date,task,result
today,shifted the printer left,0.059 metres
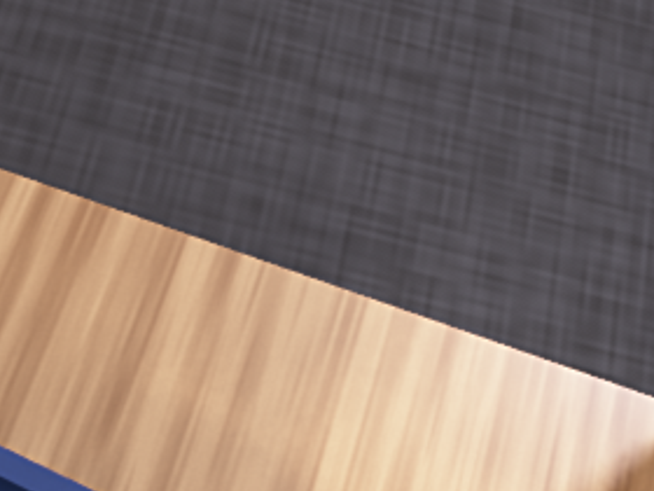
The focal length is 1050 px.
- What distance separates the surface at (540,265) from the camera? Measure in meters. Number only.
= 0.243
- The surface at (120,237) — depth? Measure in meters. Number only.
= 0.224
